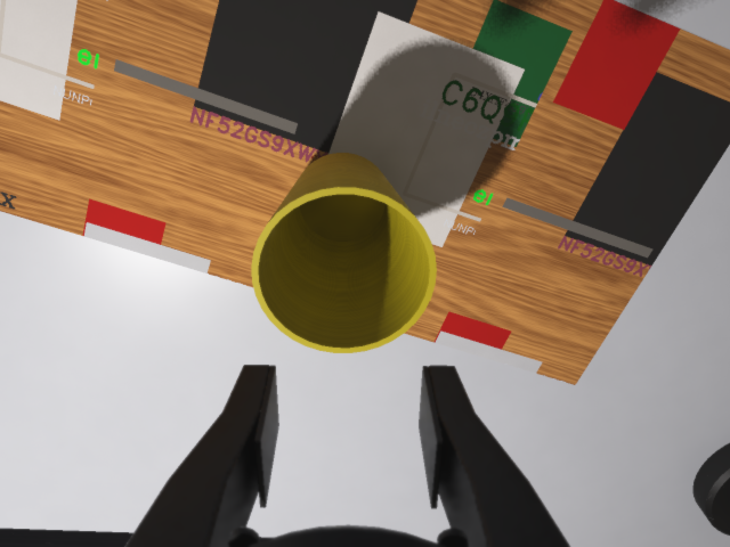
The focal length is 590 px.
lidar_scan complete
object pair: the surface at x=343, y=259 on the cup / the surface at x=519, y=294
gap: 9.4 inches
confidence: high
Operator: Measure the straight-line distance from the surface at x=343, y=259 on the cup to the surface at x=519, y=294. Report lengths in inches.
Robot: 9.4 inches
